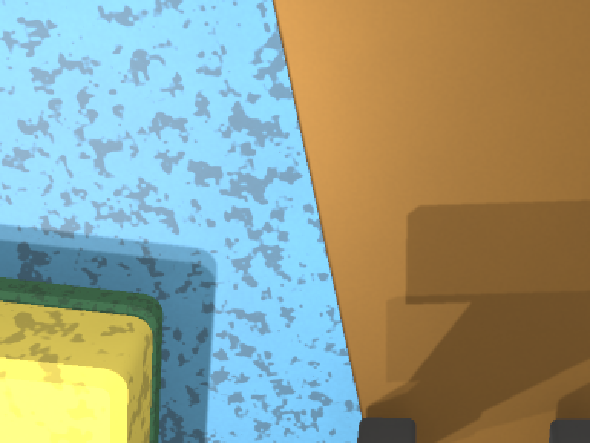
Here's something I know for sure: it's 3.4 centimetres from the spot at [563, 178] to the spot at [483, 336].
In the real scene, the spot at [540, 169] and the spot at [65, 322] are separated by 8.1 centimetres, point to point.
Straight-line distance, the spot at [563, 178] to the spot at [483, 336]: 3.4 centimetres.
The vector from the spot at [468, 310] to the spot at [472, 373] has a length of 1.4 centimetres.
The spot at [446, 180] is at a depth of 13.5 centimetres.
